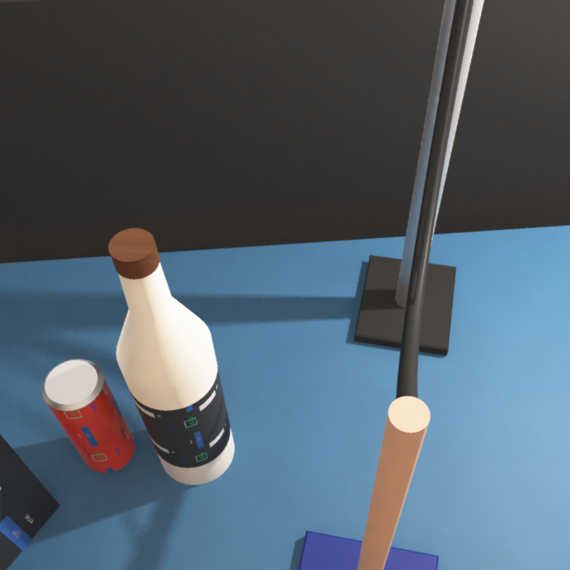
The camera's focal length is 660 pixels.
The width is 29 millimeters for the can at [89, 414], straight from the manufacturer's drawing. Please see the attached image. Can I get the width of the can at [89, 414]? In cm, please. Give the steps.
Physical size = 2.9 cm (from the question)
Answer: 2.9 cm
